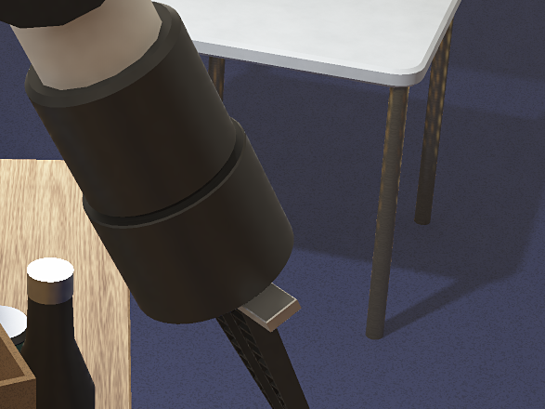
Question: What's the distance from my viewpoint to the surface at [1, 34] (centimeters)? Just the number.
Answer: 384.2

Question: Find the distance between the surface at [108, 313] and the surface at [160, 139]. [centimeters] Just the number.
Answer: 86.5

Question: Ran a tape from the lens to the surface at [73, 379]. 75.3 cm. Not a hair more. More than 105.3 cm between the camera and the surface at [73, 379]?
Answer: No

